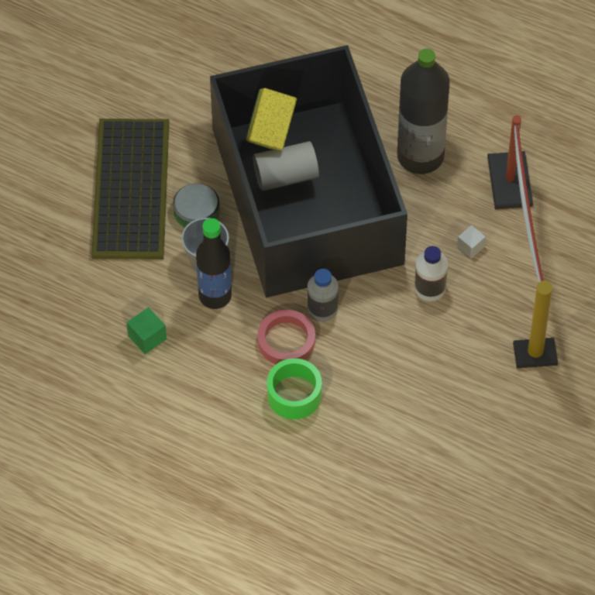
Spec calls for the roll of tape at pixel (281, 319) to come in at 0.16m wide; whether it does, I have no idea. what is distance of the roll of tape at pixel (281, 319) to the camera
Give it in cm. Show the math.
Real span ≈ 10.2 cm
Opposite edges: (258, 340), (314, 331)
Span in pixels = √((314 - 258)² + (340 - 331)²) = 57 px
Focal length ≈ 2800 px
Depth = focal length · real span / span in pixels = 2800 · 10.2 / 57 = 501.1 cm
